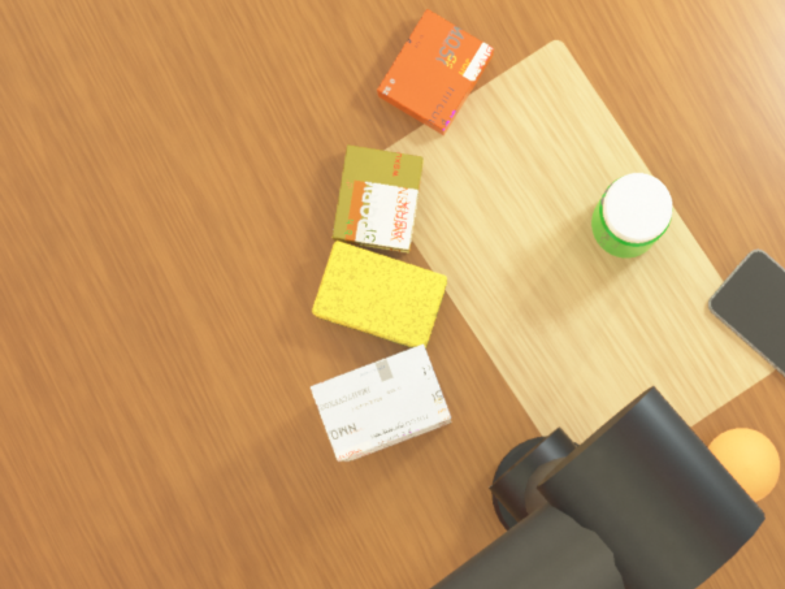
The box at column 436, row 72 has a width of 0.07 m.
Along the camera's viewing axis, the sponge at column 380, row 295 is 1.45 m out.
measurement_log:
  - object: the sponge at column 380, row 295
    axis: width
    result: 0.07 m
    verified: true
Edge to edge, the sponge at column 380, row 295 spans 0.07 m.
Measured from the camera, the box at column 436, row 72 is 1.5 m away.
